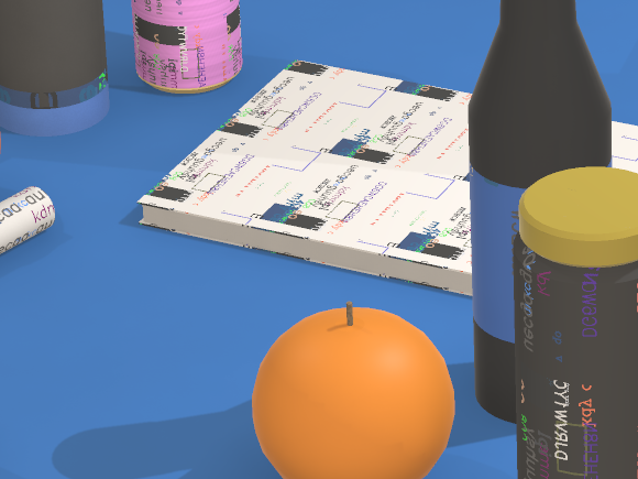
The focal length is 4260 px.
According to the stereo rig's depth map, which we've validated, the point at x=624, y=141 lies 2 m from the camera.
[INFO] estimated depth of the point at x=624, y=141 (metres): 2
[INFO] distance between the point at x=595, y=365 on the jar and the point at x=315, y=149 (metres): 0.4
